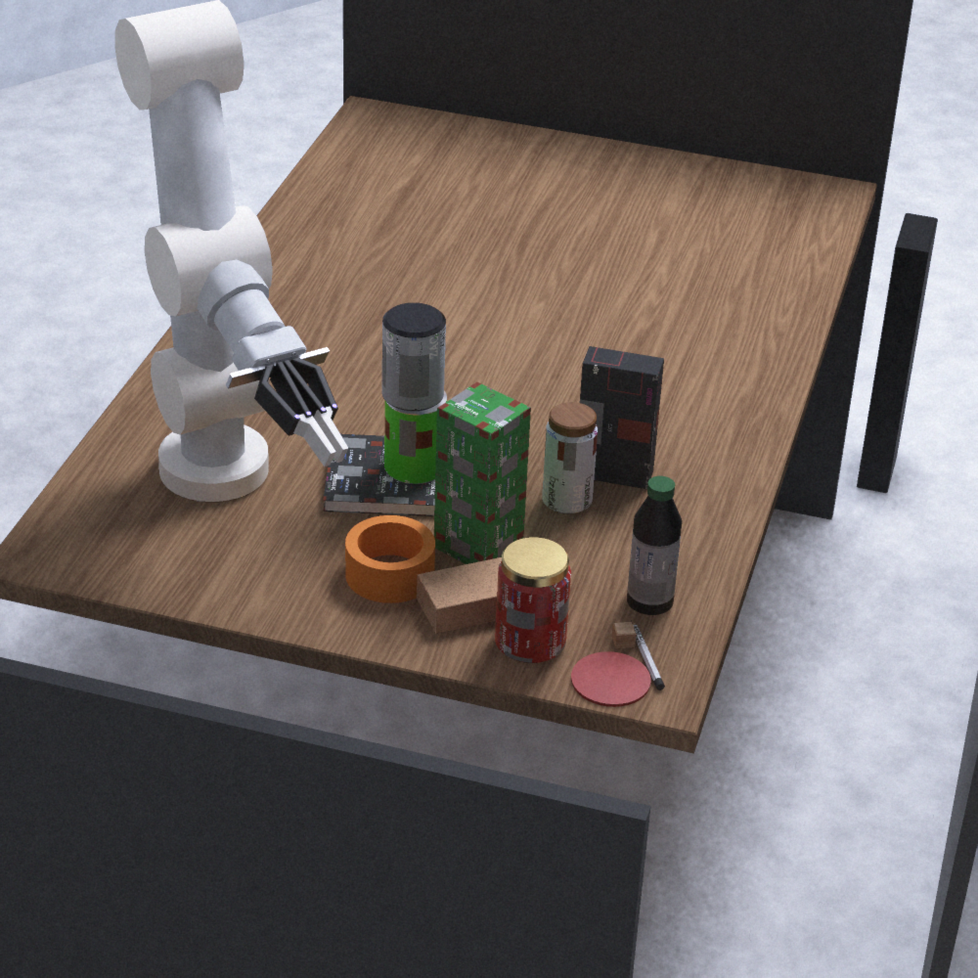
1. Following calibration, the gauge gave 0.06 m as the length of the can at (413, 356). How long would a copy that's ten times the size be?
0.6 m
